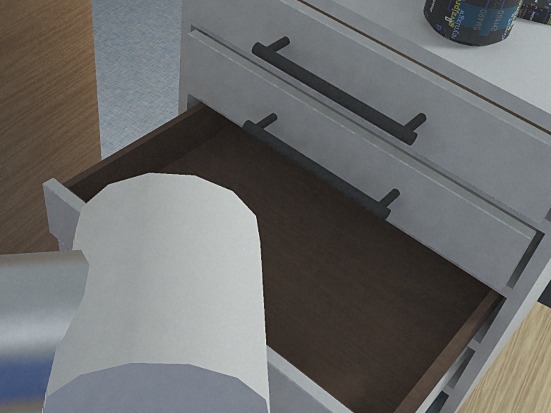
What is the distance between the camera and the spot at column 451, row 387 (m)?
0.741 metres

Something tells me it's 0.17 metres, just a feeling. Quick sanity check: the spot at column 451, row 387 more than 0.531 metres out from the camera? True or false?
True

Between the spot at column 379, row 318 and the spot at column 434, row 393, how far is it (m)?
0.088 metres

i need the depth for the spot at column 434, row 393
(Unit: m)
0.677 metres

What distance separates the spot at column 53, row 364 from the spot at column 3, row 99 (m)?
0.814 metres

